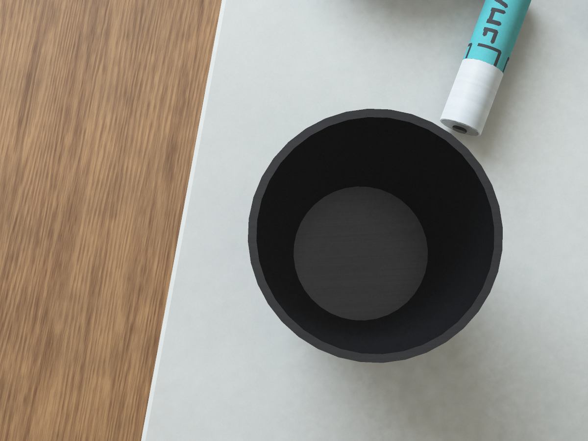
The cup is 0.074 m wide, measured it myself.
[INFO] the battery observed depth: 0.421 m
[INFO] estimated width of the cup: 0.074 m
